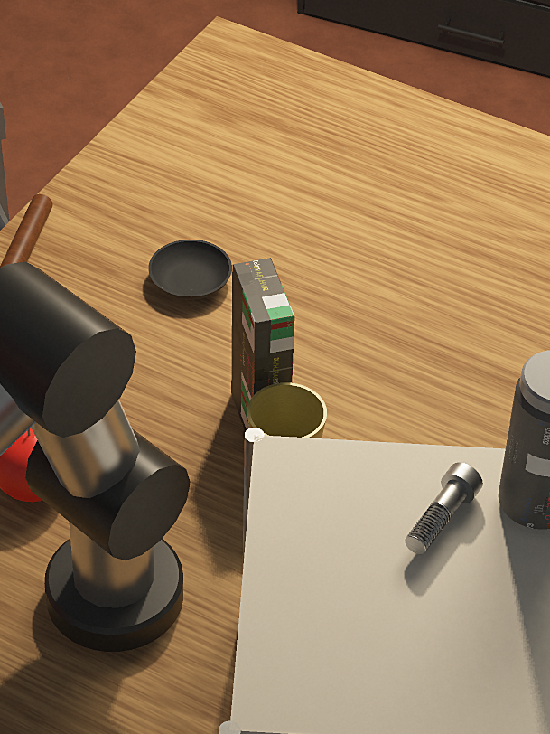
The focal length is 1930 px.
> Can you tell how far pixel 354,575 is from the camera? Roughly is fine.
Roughly 1.5 m
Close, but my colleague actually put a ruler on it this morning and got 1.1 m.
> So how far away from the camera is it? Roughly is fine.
1.1 m
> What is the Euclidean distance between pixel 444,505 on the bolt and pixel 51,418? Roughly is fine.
Roughly 0.2 m
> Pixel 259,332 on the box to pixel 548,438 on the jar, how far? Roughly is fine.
Roughly 0.3 m
